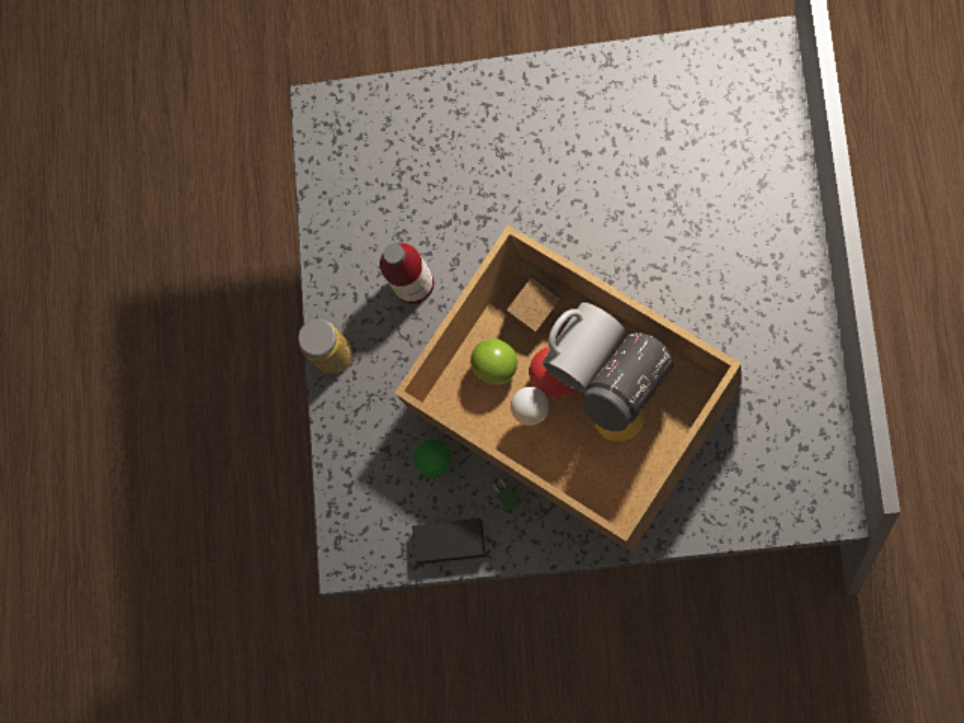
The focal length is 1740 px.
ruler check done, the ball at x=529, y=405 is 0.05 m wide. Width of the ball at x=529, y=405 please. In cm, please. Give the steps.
True size = 5.0 cm (as stated)
There's nothing to calculate: the width is 5.0 cm.
